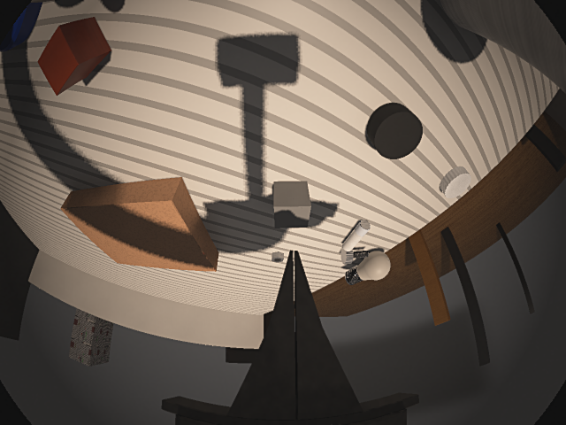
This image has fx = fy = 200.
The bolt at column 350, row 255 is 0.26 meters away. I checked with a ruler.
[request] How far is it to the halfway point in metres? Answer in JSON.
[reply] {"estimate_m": 0.13}
